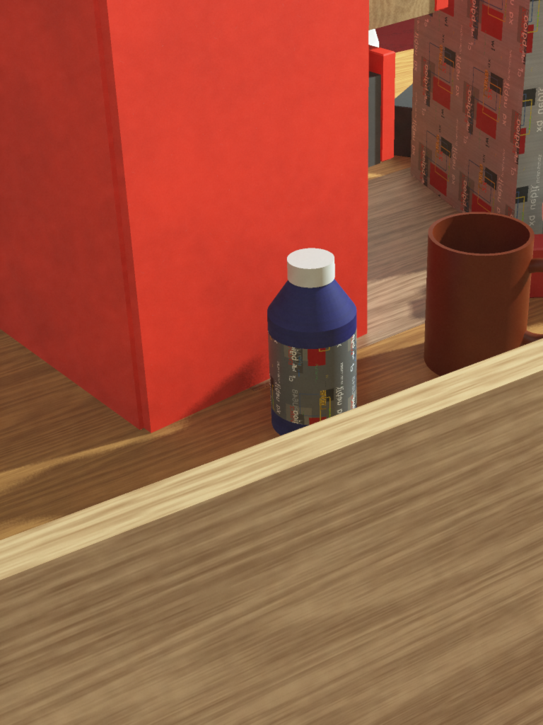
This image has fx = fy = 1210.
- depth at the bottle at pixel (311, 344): 757 mm
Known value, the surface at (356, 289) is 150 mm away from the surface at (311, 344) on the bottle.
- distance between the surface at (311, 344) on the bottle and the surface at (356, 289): 150 mm
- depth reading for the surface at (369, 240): 1079 mm
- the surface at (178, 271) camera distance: 785 mm
